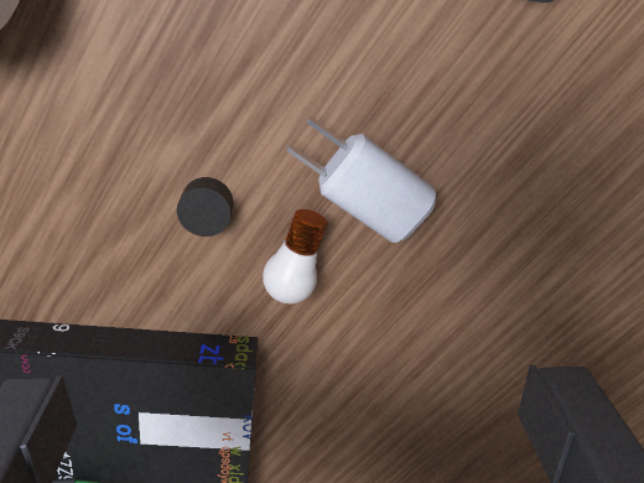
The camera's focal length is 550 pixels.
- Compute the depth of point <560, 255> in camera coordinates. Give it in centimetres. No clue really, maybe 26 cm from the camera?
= 24.3
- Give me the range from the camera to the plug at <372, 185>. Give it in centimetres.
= 20.1
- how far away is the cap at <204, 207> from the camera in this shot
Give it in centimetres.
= 21.2
